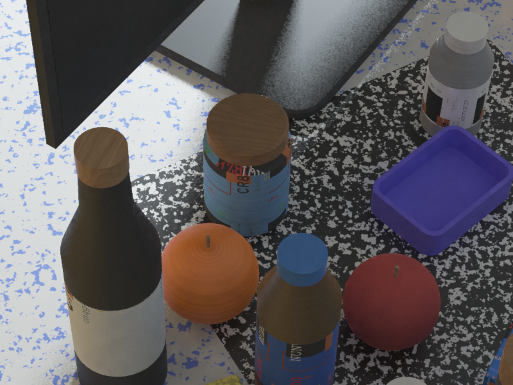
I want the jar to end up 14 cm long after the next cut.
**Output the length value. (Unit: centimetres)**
10

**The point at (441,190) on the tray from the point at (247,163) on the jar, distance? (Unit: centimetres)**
17

